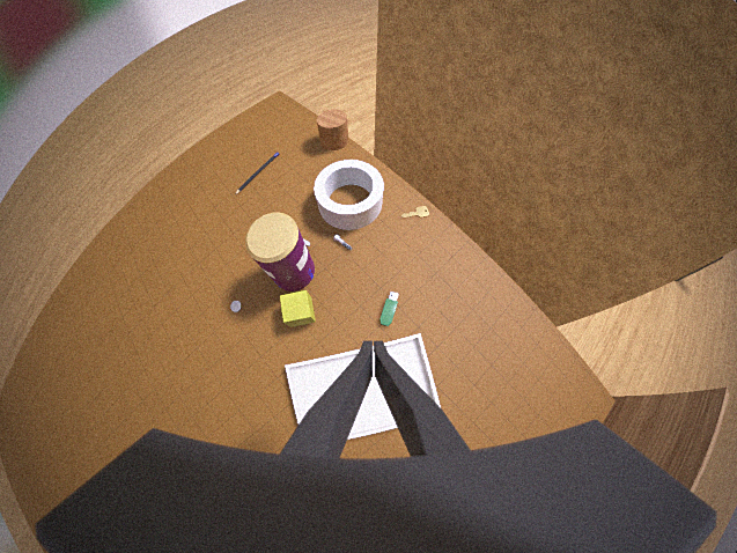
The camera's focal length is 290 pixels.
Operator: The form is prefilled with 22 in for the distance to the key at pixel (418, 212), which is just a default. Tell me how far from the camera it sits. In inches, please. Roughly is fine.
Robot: The depth at the key at pixel (418, 212) is 18 in.
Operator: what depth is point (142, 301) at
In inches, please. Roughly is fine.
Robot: Point (142, 301) sits 16 in from the camera.
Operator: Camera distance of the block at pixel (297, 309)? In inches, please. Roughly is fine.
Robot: The depth at the block at pixel (297, 309) is 15 in.
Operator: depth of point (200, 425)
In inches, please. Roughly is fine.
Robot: Measured from the camera, point (200, 425) is 14 in away.
